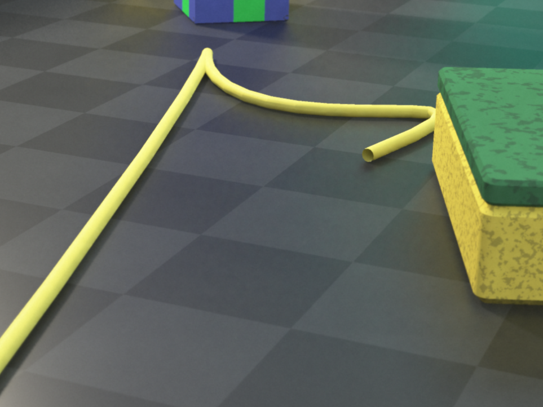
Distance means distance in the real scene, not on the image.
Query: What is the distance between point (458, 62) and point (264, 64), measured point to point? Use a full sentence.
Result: As the crow flies, point (458, 62) to point (264, 64) is 7.4 cm.
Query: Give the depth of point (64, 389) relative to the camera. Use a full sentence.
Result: The z-distance from the camera to point (64, 389) is 24.1 cm.
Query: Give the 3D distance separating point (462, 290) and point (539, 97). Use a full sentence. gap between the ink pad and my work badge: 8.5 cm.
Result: As the crow flies, point (462, 290) to point (539, 97) is 7.1 cm.
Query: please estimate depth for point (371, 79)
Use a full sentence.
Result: Along the camera's viewing axis, point (371, 79) is 46.2 cm out.
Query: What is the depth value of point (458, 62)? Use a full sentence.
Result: Measured from the camera, point (458, 62) is 48.9 cm away.
